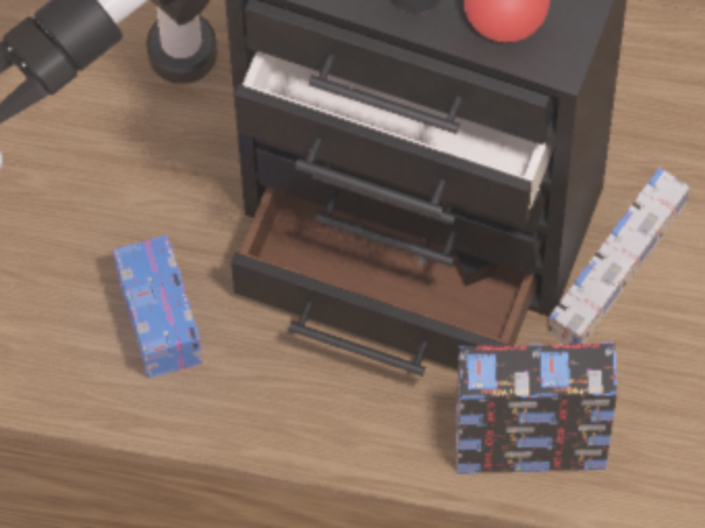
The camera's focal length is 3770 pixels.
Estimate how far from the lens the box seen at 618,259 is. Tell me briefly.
About 392 centimetres.
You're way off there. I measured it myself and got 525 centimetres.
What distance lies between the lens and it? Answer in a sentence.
The camera is 525 centimetres from the box seen at 618,259.
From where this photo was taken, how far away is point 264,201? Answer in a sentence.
The depth is 523 centimetres.
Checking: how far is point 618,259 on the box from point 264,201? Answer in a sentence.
It comes to 50 centimetres.
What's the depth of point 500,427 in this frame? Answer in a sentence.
It's 503 centimetres away.
